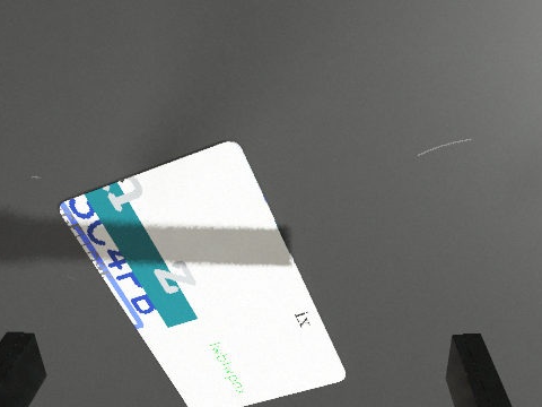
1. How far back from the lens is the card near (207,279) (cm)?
15.4 centimetres
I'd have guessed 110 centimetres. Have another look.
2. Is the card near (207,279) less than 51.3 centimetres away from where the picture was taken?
yep
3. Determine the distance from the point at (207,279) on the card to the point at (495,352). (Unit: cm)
9 centimetres
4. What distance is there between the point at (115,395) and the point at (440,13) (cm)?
15.2 centimetres
